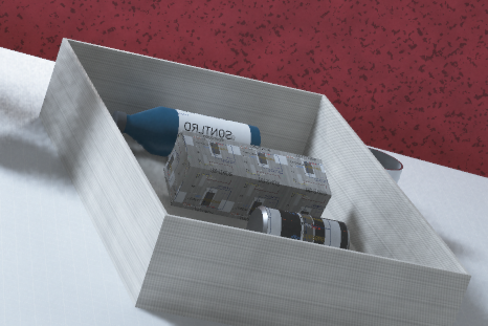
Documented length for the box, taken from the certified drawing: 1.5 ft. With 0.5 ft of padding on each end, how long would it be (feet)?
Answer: 2.5
